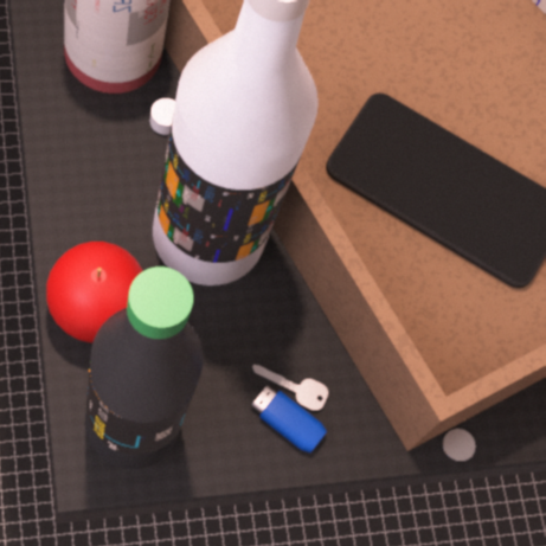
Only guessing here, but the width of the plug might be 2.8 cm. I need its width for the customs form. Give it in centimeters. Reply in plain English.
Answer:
The physical width of the plug comes out to 2.1 cm.
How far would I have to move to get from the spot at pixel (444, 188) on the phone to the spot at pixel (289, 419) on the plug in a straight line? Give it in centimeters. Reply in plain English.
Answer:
The direct distance between the spot at pixel (444, 188) on the phone and the spot at pixel (289, 419) on the plug works out to 20 cm.
